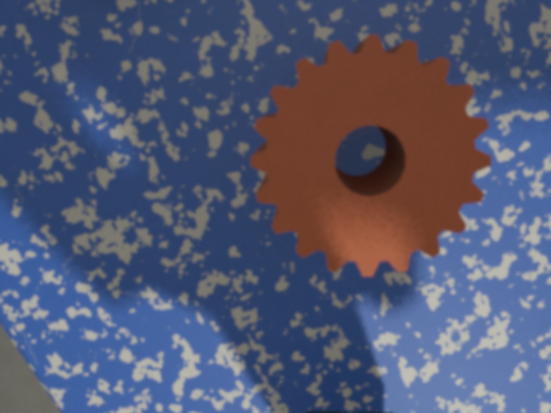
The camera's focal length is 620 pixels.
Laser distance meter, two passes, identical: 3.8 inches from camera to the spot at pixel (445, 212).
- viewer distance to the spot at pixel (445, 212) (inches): 3.8
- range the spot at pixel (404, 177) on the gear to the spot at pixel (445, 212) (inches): 0.3
